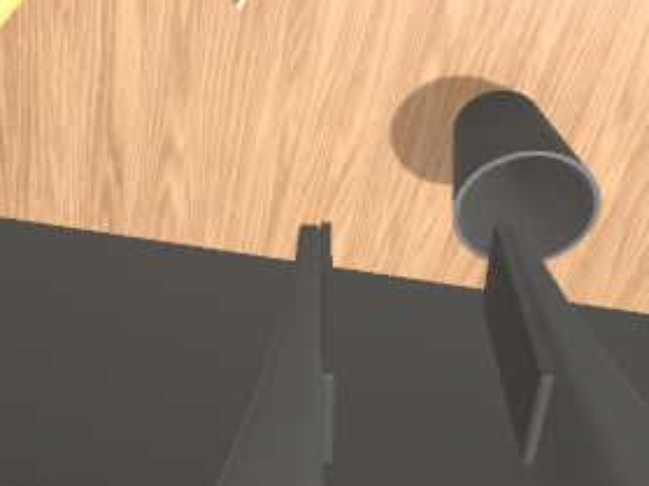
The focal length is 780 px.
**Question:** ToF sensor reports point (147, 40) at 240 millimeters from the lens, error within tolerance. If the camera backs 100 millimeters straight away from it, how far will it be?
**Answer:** 340 millimeters.

